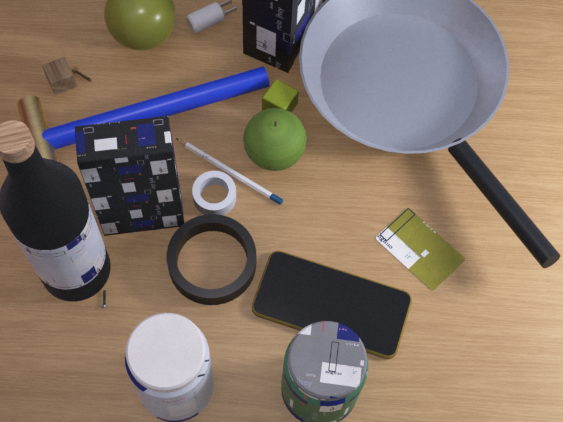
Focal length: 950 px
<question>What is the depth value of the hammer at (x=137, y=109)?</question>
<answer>Looks like 1081 mm.</answer>
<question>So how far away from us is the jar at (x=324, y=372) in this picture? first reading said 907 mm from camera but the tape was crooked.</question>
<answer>Somewhere near 868 mm.</answer>
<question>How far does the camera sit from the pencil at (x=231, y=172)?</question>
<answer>1074 mm.</answer>
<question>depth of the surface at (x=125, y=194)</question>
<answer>Close to 958 mm.</answer>
